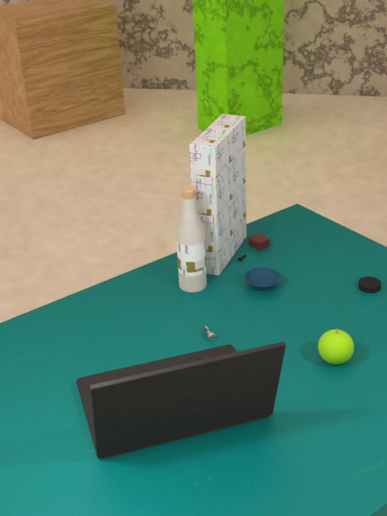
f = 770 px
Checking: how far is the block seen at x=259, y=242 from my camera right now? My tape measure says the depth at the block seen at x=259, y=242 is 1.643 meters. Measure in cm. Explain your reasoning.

Distance ≈ 164.3 cm (as stated)
So the depth is 164.3 cm.
